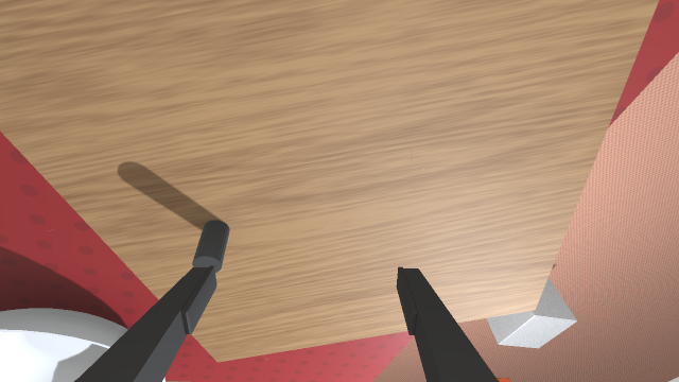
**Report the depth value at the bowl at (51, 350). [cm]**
31.2 centimeters.

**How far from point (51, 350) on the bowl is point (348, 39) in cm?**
38 centimeters.

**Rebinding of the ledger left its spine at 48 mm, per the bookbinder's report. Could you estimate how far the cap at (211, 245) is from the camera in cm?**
21.4 centimeters.

